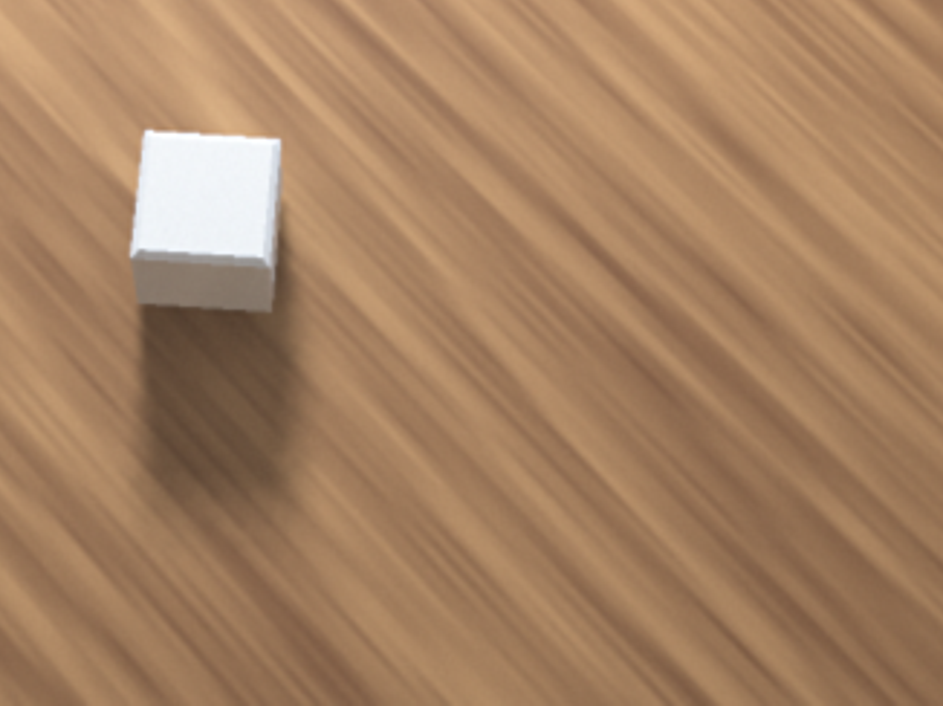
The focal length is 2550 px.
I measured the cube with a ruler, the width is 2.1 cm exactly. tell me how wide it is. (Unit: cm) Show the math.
Physical size = 2.1 cm (your figure)
No estimate is needed, so the answer is 2.1 cm.
